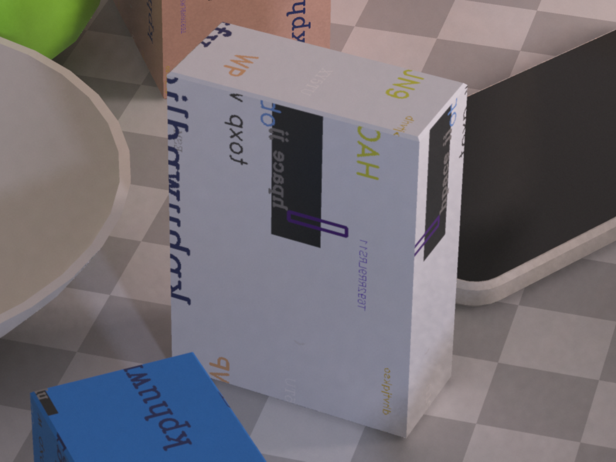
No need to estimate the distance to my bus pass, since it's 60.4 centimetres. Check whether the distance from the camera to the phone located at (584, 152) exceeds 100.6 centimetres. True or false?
False

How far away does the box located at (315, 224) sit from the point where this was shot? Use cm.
64

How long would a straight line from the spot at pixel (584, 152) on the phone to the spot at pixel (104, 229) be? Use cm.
16

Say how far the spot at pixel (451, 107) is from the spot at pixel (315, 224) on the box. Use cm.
4.5

